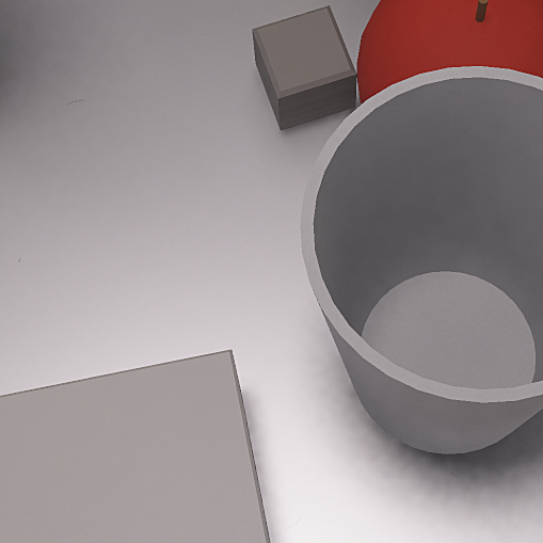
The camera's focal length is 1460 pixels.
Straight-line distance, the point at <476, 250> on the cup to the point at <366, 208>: 5.5 centimeters.
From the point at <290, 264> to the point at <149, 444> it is 8.6 centimeters.
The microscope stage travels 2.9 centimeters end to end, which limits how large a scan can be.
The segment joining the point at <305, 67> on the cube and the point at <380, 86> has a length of 3.4 centimeters.
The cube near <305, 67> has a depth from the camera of 43.8 centimeters.
